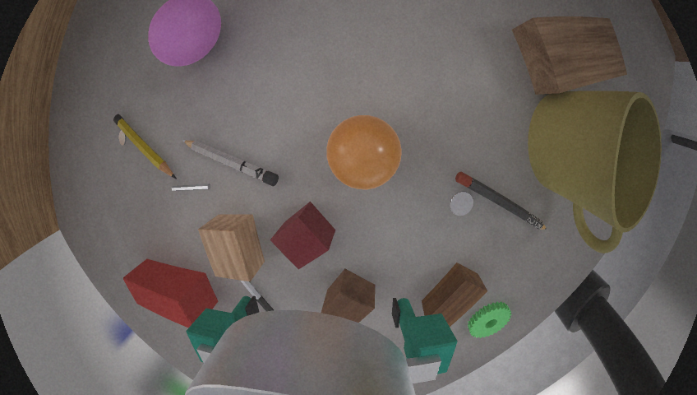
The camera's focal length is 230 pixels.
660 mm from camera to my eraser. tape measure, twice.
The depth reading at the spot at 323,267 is 185 mm.
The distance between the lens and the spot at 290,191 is 165 mm.
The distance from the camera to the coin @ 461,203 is 152 mm.
